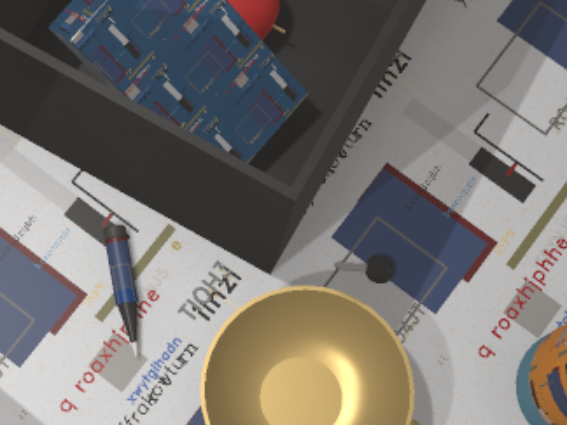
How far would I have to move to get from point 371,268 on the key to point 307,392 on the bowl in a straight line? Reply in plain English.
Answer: Approximately 105 mm.
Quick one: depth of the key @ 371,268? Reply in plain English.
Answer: It's about 1012 mm away.
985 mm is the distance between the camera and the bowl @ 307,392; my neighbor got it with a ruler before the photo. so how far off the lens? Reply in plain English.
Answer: The depth is 985 mm.
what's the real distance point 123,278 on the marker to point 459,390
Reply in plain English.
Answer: It comes to 259 mm.
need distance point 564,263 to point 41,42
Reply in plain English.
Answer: 430 mm
